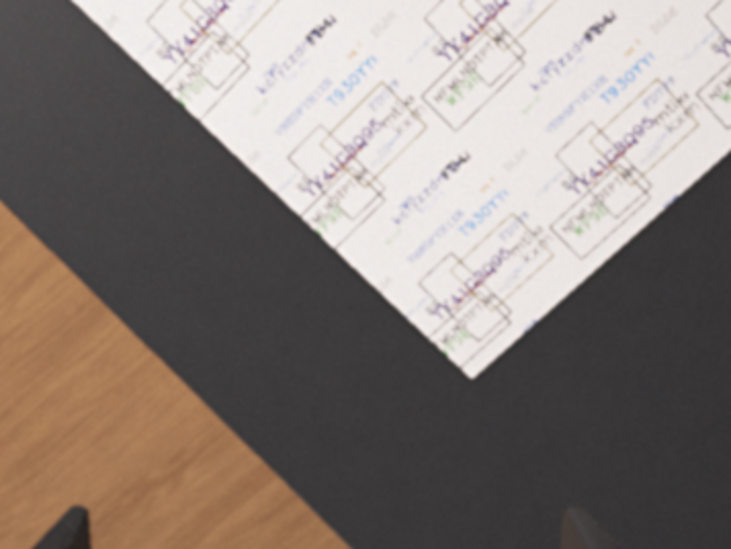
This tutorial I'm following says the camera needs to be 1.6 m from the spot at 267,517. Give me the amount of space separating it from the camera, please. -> Depth: 1.292 m.
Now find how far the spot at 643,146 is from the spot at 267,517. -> ~1.021 m
